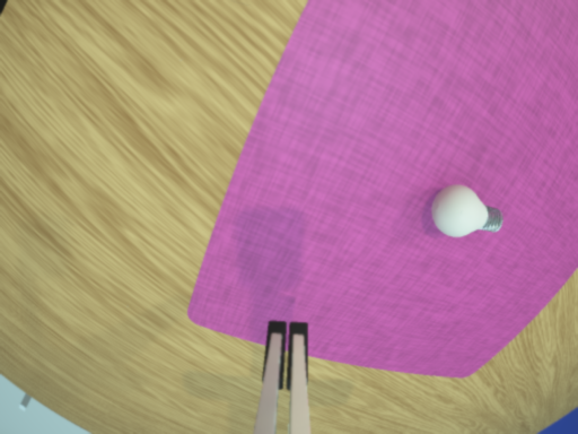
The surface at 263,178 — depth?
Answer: Approximately 5.7 in
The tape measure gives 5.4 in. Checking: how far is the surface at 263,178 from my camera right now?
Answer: 5.4 in
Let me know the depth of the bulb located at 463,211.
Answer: Approximately 4.7 in
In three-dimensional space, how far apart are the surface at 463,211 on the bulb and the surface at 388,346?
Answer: Approximately 5.2 in
